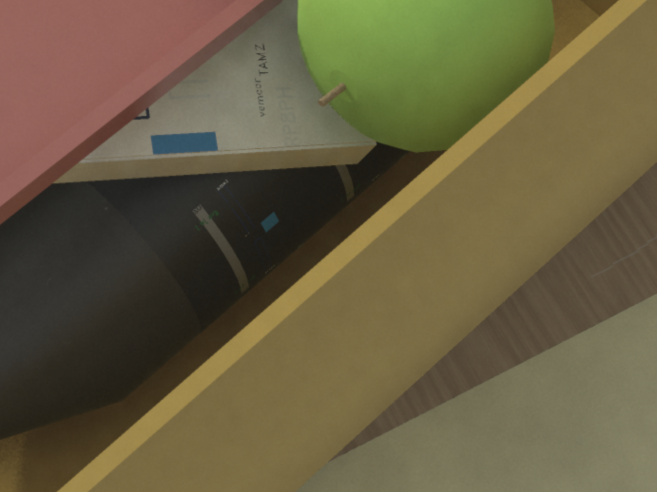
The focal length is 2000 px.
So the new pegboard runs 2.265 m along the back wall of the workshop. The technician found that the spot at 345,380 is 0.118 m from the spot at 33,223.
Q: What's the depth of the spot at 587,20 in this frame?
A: 0.779 m.
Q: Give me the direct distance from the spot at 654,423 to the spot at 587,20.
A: 0.163 m.
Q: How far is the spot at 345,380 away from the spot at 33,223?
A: 0.118 m.
